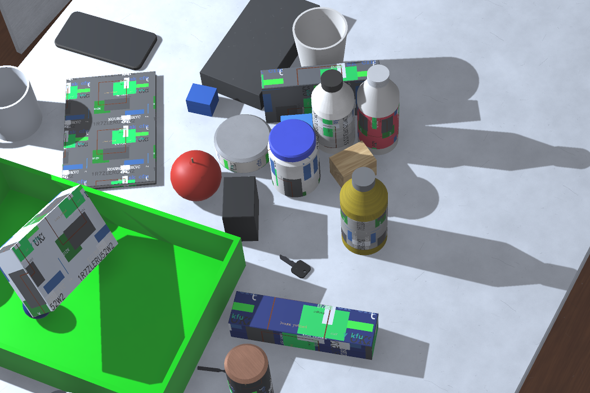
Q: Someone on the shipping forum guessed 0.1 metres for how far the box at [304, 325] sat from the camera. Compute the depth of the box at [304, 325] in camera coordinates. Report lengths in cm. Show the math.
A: Real size ≈ 6.0 cm
Opposite edges: (299, 347), (306, 302)
Apparent size = √((306 − 299)² + (347 − 302)²) = 46 px
Focal length ≈ 1220 px
Depth = focal length × real size / apparent size = 1220 × 6.0 / 46 = 159.1 cm
